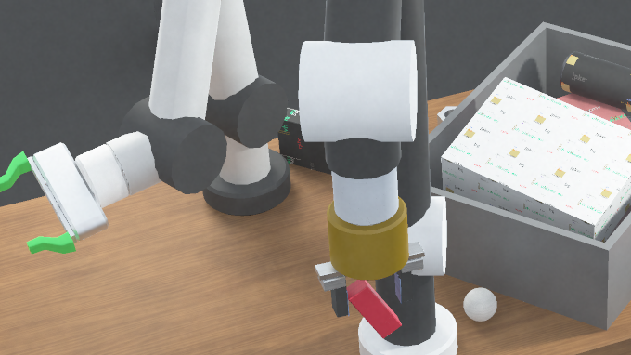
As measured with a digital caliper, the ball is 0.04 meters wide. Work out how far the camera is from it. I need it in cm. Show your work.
Real size ≈ 4.0 cm (given)
Edge pixels: (468, 292), (491, 315)
Size in the image = sqrt((491 - 468)^2 + (315 - 292)^2) = 33 px
Focal length ≈ 1920 px
Depth = focal length * real size / size in the image = 1920 * 4.0 / 33 = 232.7 cm
